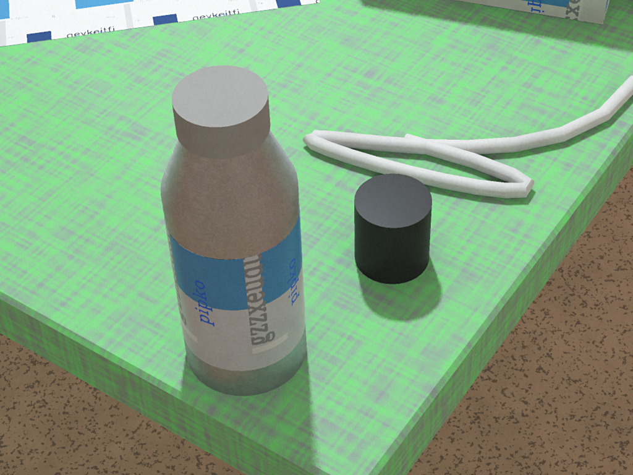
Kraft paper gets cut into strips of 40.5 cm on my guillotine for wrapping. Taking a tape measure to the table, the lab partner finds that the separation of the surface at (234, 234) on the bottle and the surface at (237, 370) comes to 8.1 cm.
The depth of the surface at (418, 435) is 54 cm.
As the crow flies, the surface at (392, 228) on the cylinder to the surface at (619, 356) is 102.6 cm.
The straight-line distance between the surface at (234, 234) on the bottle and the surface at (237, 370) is 8.1 cm.
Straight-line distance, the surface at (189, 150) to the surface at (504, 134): 24.2 cm.
